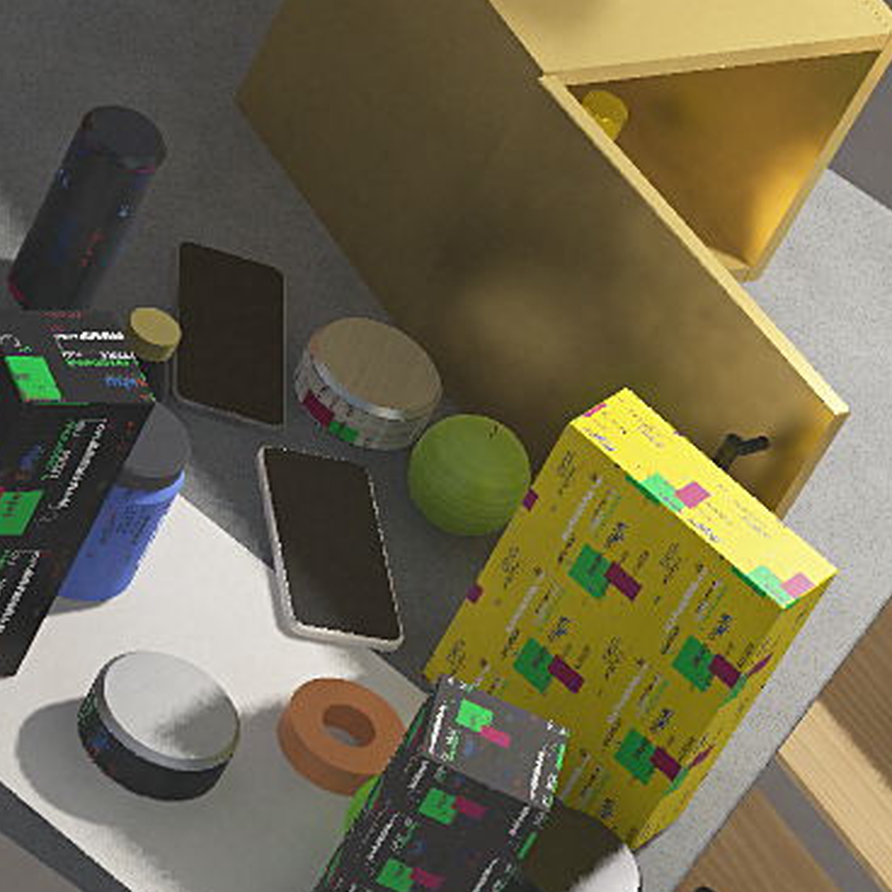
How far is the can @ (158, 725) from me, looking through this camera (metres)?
about 2.84 metres
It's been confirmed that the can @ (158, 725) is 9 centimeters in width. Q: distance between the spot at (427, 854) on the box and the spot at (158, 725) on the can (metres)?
about 0.21 metres
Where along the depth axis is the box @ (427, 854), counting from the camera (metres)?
about 2.92 metres
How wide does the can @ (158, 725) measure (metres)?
0.09 metres
